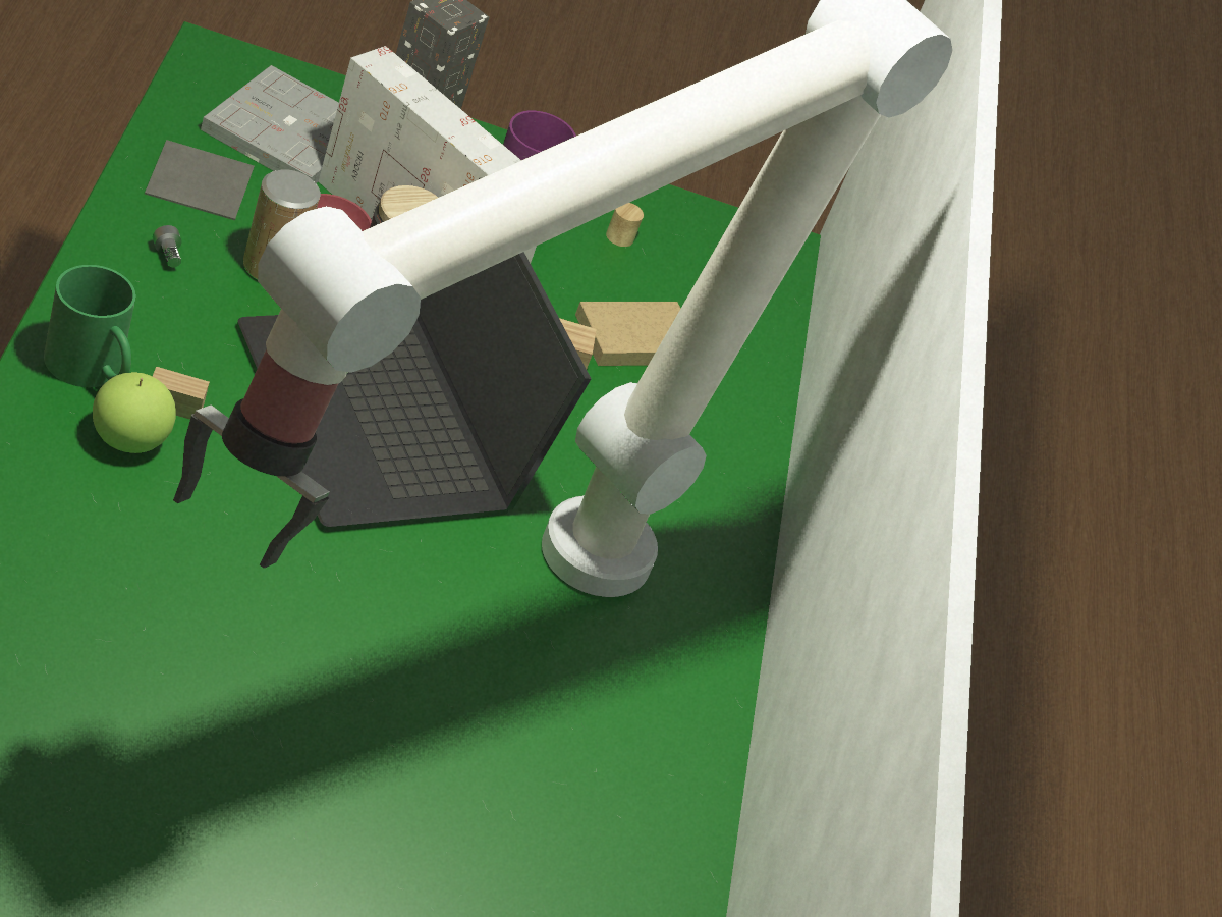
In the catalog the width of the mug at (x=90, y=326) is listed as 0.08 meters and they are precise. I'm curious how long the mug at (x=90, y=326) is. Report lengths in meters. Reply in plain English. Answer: 0.13 meters end to end.
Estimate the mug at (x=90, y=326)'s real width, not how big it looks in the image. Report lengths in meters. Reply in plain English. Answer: 0.08 meters
